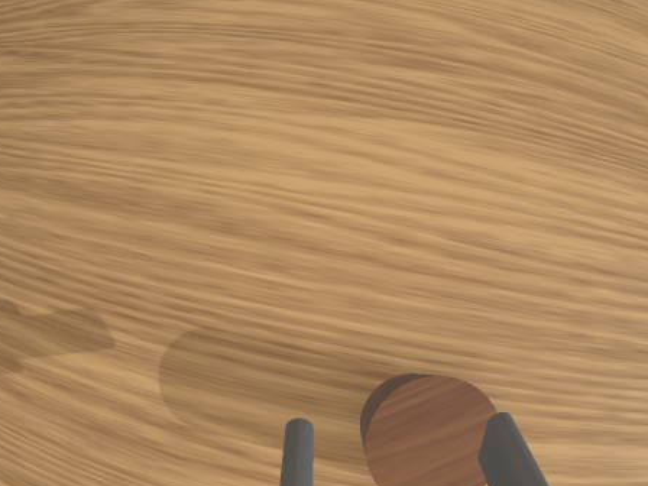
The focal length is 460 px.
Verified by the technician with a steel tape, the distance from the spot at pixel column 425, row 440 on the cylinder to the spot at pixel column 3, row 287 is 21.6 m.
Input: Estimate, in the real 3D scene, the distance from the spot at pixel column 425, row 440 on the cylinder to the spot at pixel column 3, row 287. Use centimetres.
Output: It looks closer to 21.6 cm, so I'd double-check that 21.6 m.
